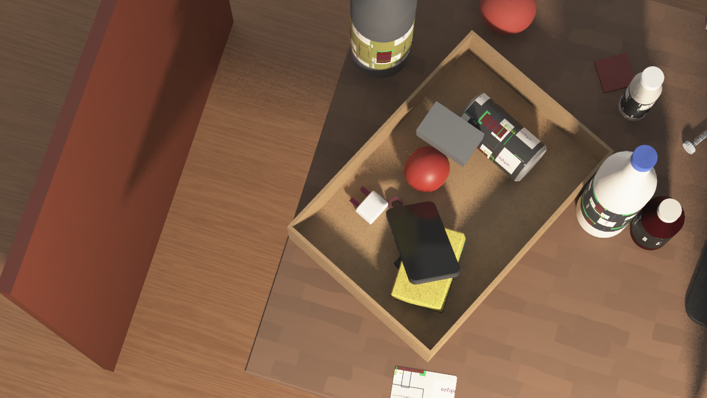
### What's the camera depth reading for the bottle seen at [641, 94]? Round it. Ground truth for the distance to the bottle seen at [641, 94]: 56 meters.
That 56 meters doesn't fit this picture. I'd estimate 2 meters.

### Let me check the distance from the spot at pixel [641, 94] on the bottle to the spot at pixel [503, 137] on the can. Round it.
0.2 meters

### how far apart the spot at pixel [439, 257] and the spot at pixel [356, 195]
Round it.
0.2 meters

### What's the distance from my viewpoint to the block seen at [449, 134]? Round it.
2 meters

